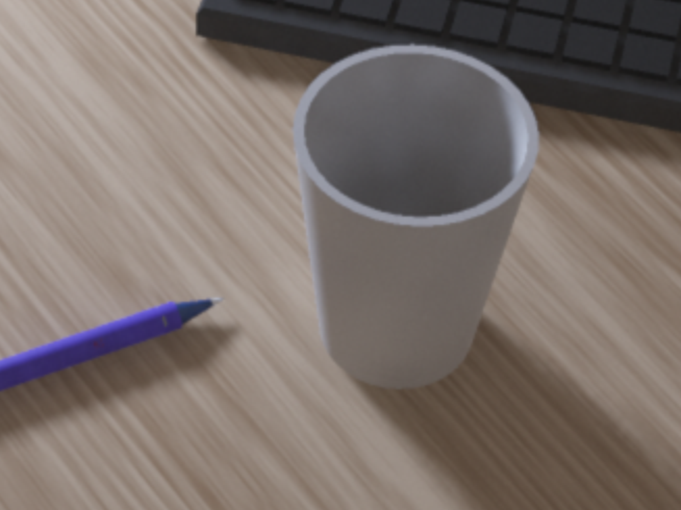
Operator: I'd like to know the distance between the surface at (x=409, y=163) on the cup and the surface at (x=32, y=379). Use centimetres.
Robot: 13 cm.
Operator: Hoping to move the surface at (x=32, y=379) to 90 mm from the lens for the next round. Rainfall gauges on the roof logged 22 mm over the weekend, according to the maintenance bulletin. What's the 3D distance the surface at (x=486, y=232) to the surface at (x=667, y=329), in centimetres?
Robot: 10.3 cm.
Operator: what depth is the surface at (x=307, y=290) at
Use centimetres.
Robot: 66.9 cm.
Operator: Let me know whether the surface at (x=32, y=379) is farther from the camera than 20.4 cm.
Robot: Yes.
